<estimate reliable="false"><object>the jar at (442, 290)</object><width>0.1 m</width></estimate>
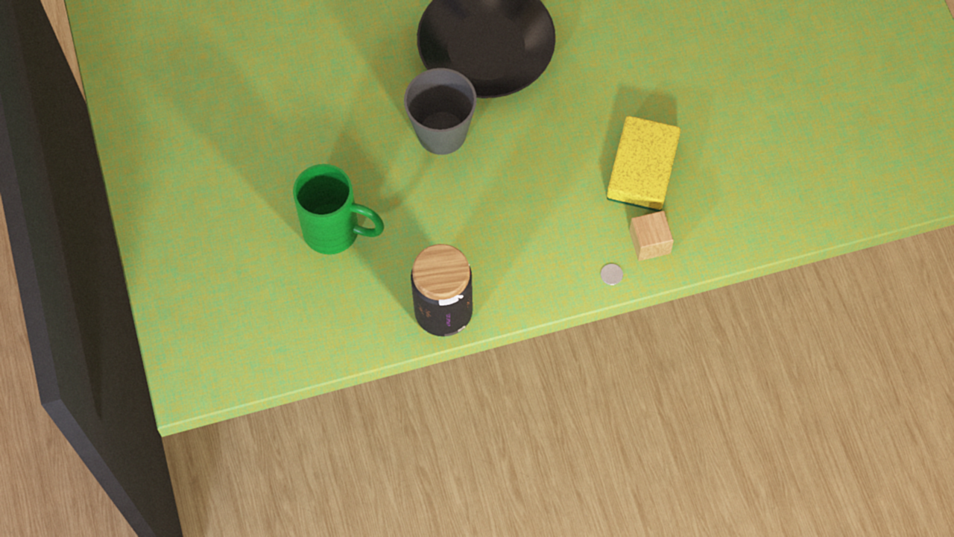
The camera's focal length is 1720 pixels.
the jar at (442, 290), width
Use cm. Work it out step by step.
Distance ~ 184.7 cm
Edge pixels: (412, 290), (472, 290)
Span in pixels = 472 - 412 = 60 px
Real span = distance * span in pixels / focal length = 184.7 * 60 / 1720 = 6.4 cm
